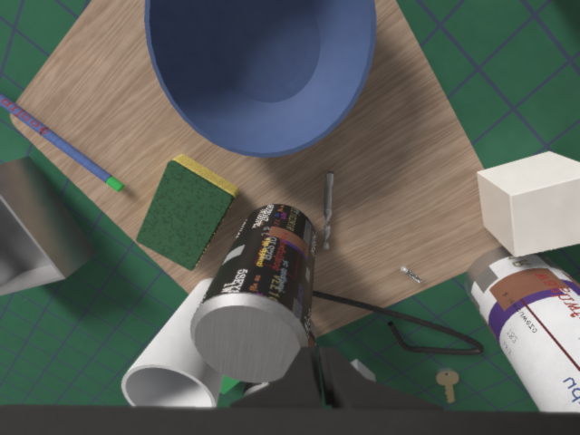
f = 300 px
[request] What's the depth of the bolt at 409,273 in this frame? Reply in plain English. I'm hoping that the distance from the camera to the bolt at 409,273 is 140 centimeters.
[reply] Roughly 26.6 centimeters from the viewpoint.
